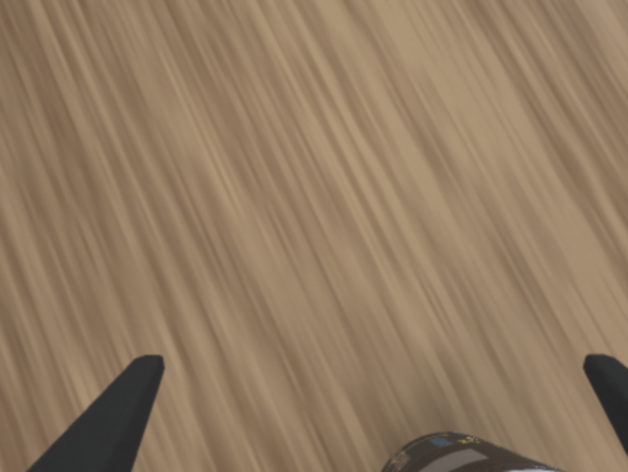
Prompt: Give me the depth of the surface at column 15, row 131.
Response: 11.4 in.

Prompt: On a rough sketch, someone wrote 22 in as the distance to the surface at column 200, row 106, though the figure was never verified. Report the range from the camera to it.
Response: 11.4 in.

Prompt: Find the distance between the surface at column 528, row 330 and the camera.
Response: 10 in.

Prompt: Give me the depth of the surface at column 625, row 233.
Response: 10.3 in.

